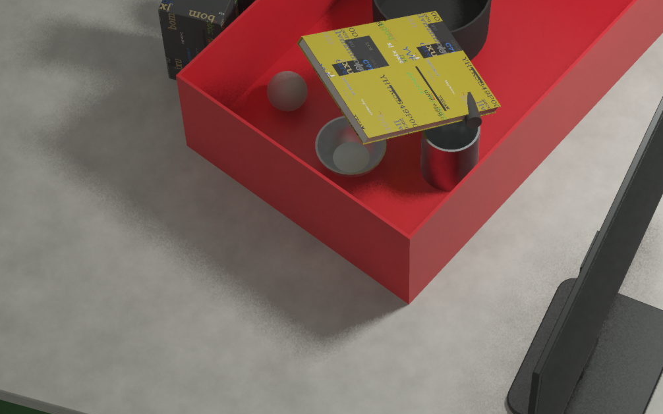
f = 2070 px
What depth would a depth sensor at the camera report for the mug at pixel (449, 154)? 2.77 meters
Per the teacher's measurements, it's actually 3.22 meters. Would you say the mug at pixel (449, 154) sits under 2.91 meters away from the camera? no
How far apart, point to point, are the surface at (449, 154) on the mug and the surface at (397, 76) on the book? 0.15 meters
